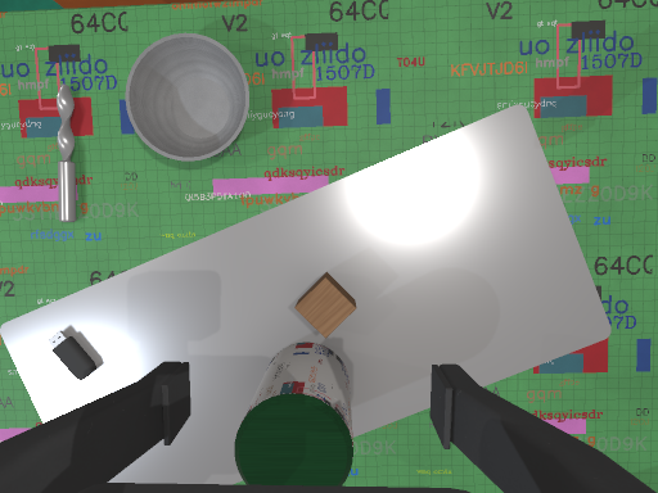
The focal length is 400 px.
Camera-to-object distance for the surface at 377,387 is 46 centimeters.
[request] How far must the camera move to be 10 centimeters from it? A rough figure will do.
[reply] 36 centimeters.
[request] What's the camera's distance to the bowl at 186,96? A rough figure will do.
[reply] 44 centimeters.
